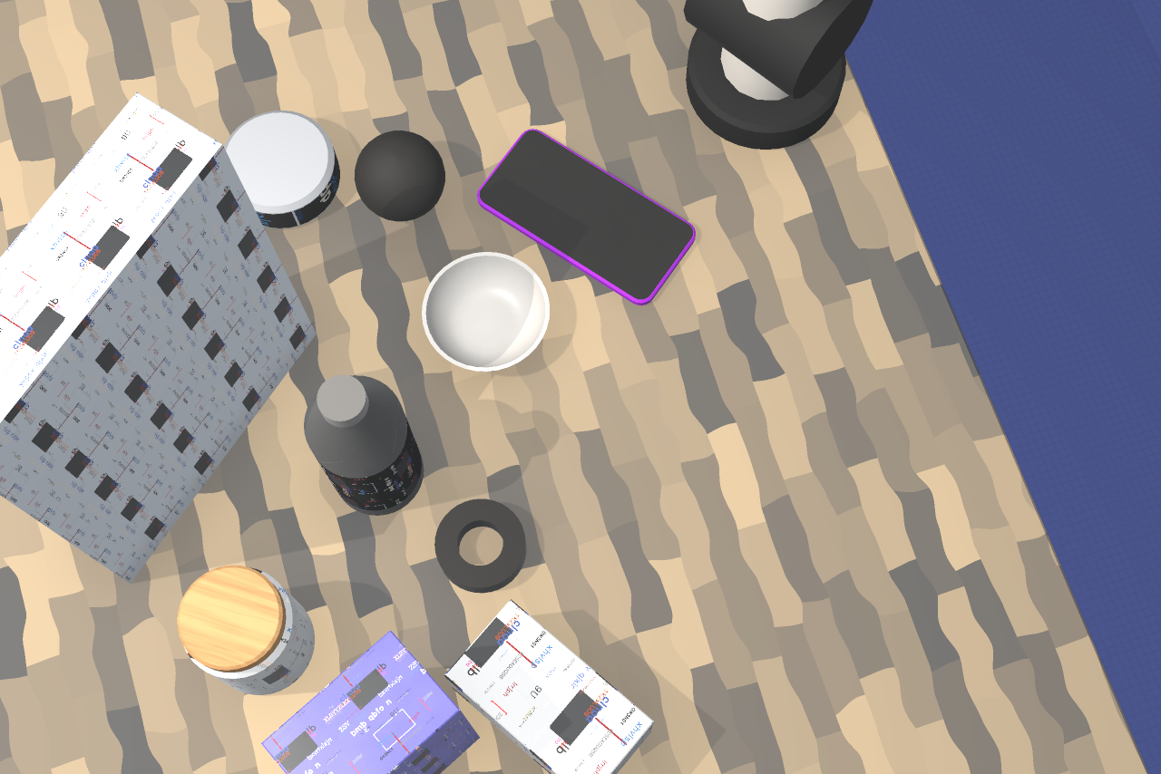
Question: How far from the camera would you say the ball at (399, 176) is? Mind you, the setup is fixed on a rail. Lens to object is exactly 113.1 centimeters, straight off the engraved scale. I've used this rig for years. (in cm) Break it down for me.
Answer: Distance = 113.1 cm (from the question)
There's nothing to calculate: the depth is 113.1 cm.
